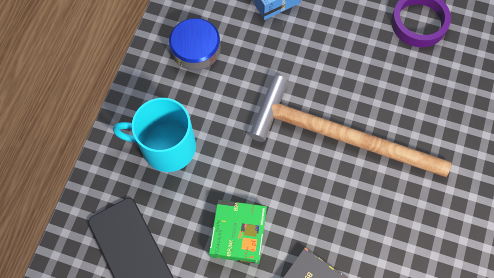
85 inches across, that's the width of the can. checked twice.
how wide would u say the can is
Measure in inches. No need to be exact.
I think there's been a mix-up: it looks like 3 inches, not 85 inches.

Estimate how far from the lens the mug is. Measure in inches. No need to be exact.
40 inches

